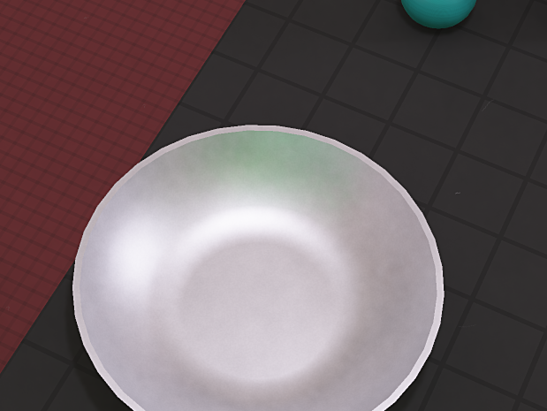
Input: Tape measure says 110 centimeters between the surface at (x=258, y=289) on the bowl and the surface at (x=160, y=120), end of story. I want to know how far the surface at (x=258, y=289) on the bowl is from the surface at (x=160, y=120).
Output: 110 centimeters
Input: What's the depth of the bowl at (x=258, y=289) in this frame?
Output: 59.2 centimeters
